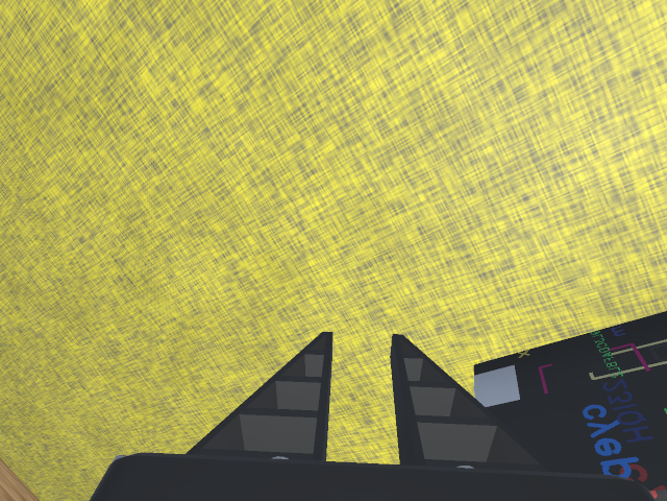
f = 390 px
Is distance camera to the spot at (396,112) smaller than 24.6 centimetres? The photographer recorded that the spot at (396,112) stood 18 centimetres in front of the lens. yes
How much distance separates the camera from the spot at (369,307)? 22.6 centimetres
